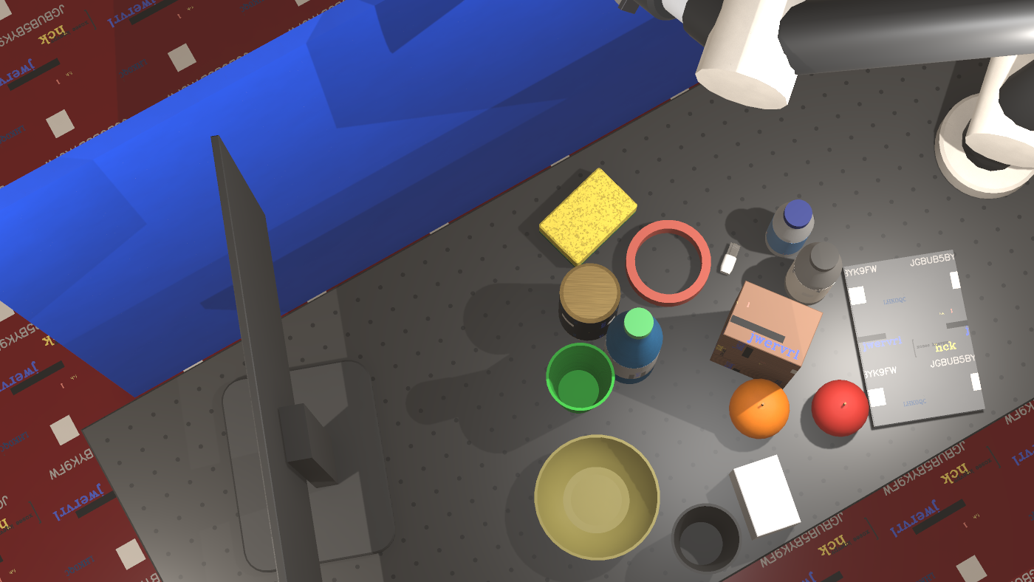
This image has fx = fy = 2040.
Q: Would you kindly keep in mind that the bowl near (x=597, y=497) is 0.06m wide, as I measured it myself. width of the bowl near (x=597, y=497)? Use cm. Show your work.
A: Actual size ≈ 6.0 cm (from the question)
No estimate is needed, so the answer is 6.0 cm.
